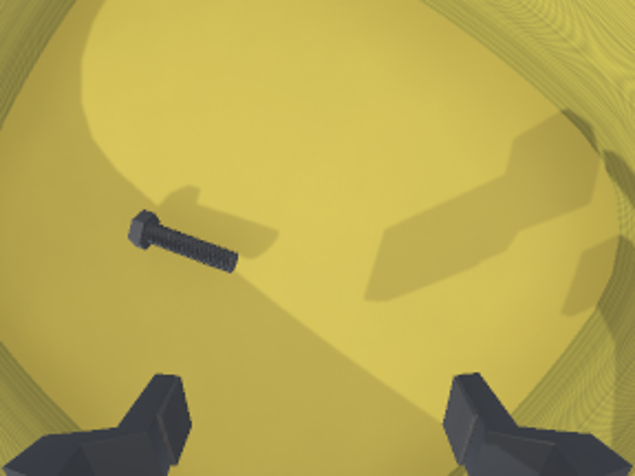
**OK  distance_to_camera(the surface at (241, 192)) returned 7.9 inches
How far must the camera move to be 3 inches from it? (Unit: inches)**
It works out to 4.9 inches.

